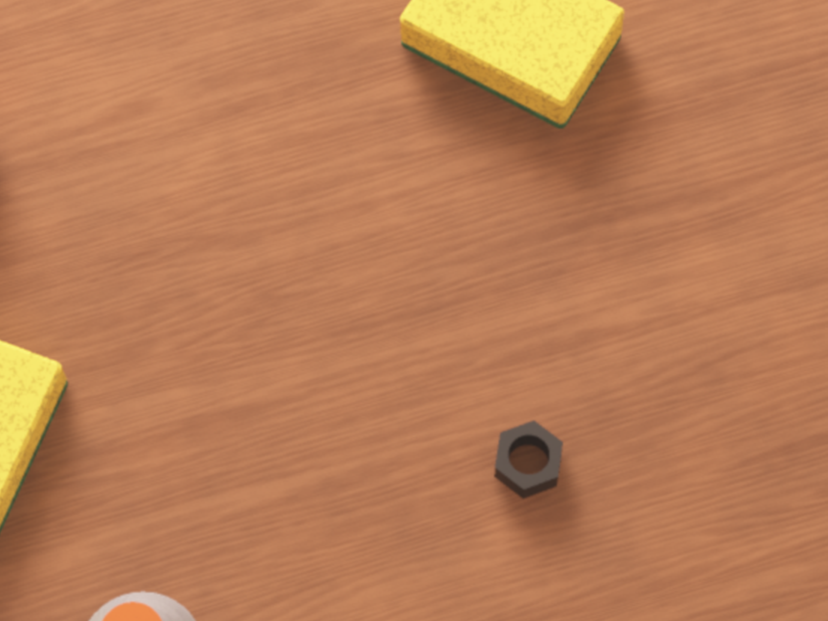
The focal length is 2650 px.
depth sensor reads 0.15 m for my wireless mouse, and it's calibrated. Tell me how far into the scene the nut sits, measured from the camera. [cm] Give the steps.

Physical span ~ 3.1 cm
Endpoints: (498, 455), (558, 463)
Apparent span = sqrt((558 - 498)**2 + (463 - 455)**2) = 61 px
Depth = focal length * physical span / apparent span = 2650 * 3.1 / 61 = 134.7 cm
